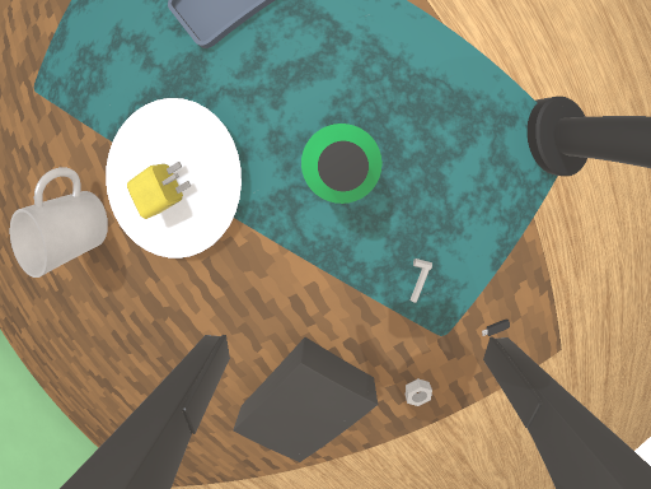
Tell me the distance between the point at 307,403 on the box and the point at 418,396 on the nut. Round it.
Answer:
16 cm
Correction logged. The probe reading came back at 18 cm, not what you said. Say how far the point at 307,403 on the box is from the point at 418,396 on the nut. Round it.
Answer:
18 cm
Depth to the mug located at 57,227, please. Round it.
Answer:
27 cm
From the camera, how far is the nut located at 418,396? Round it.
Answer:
42 cm
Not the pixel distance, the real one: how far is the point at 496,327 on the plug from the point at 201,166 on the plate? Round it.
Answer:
44 cm
